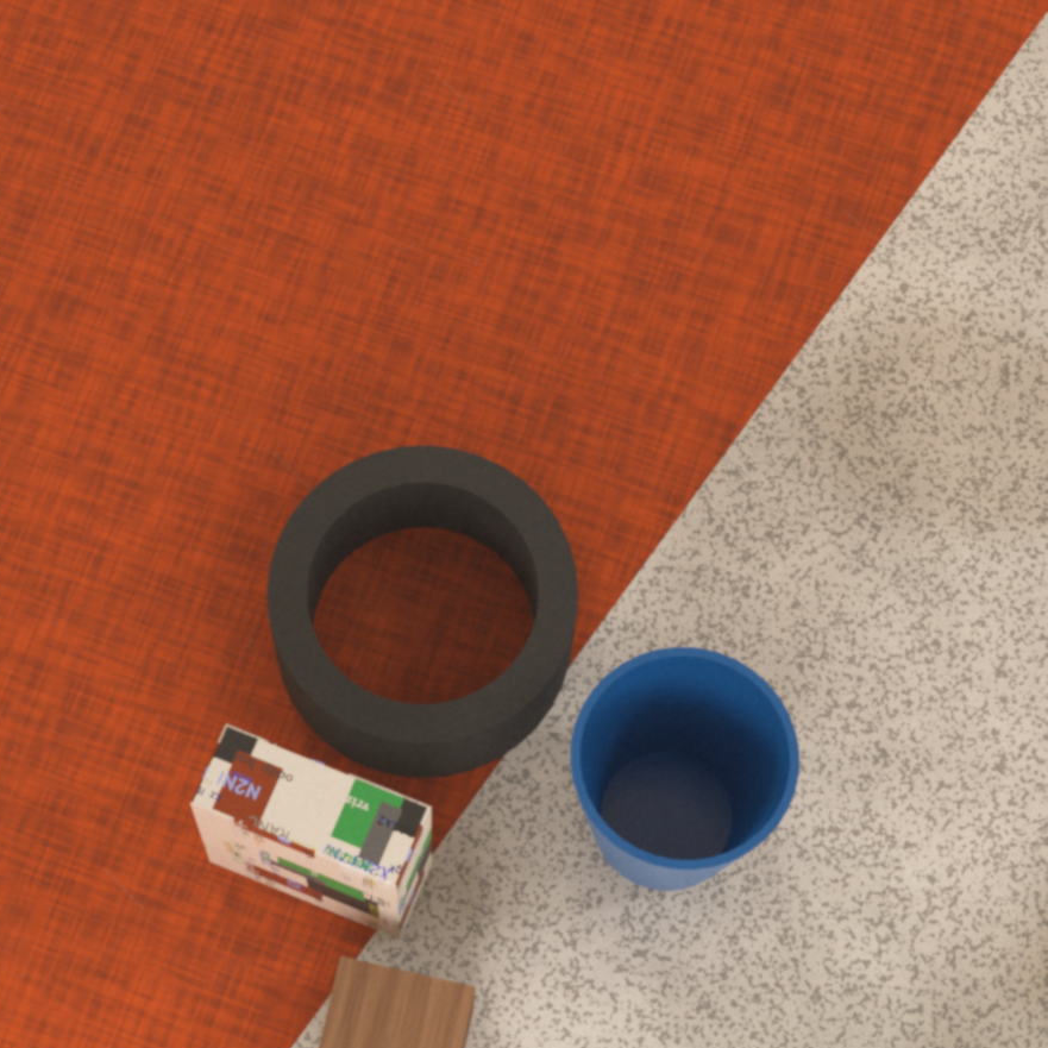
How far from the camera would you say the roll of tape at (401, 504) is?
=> about 1048 mm
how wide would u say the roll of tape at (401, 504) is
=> about 101 mm
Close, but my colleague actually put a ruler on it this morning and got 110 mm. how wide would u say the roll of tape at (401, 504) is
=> 110 mm
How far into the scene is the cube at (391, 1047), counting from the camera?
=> about 1069 mm
